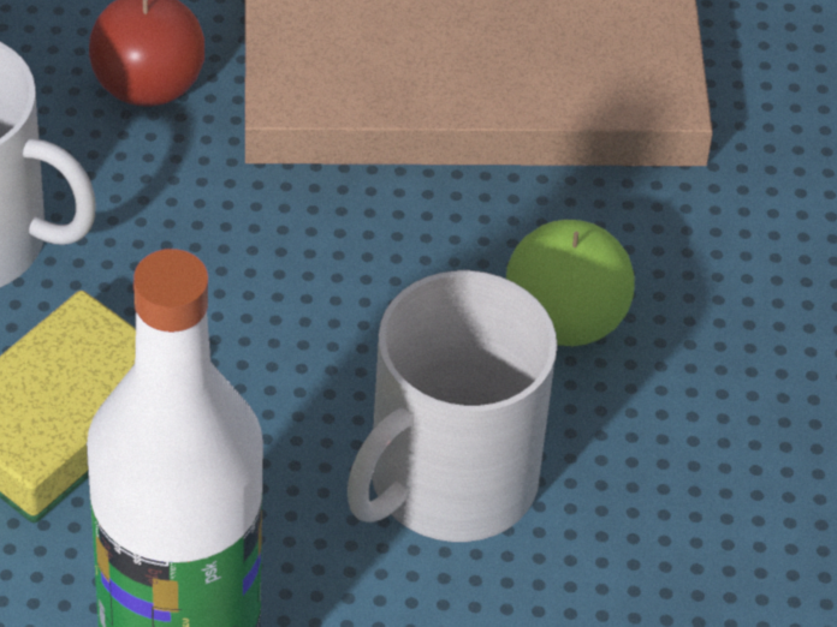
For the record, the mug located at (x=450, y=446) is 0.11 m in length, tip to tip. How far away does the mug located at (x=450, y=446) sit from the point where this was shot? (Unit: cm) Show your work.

Physical span = 11.0 cm (from the question)
Opposite edges: (432, 537), (485, 274)
Apparent span = sqrt((485 - 432)**2 + (537 - 274)**2) = 268 px
Focal length ~ 3090 px
Depth = focal length * physical span / apparent span = 3090 * 11.0 / 268 = 126.8 cm
